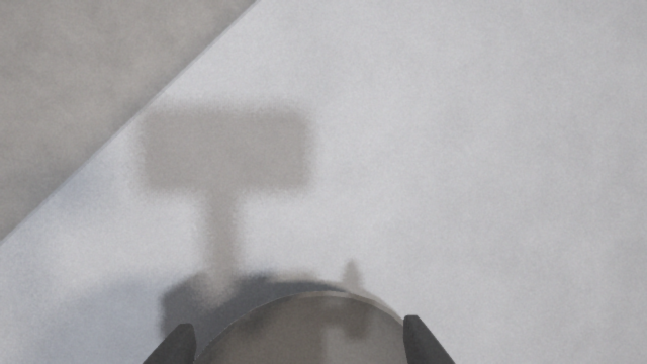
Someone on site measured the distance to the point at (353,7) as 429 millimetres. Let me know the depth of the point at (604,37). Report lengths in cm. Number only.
52
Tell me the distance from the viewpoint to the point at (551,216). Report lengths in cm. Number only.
51.8
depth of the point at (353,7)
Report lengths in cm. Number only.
42.9
